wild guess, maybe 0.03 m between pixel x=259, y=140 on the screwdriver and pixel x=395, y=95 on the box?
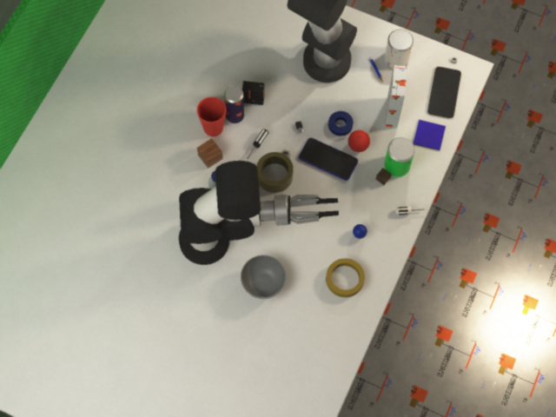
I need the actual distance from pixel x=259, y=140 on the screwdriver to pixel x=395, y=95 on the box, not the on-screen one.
0.41 m
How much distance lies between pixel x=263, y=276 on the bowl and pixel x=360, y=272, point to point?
0.26 m
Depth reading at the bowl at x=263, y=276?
2.88 m
